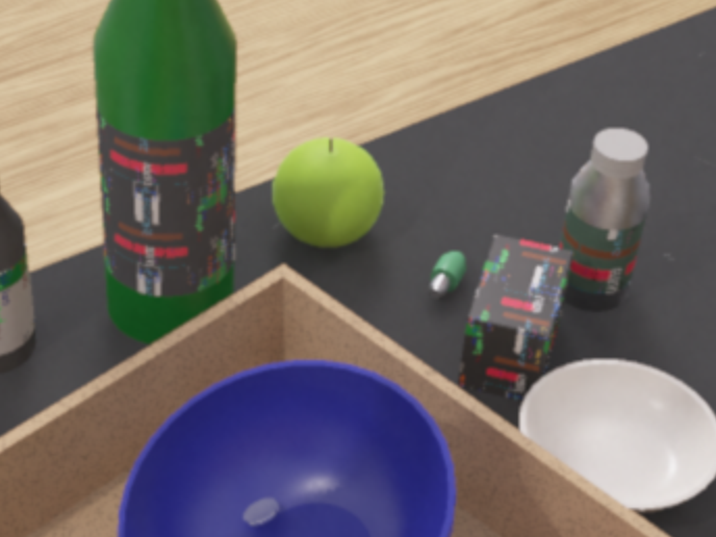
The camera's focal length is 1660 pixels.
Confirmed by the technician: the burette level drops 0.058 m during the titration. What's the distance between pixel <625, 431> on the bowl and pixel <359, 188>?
It comes to 0.217 m.
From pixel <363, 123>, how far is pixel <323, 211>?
Approximately 1.333 m.
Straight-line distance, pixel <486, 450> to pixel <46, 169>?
Straight line: 1.459 m.
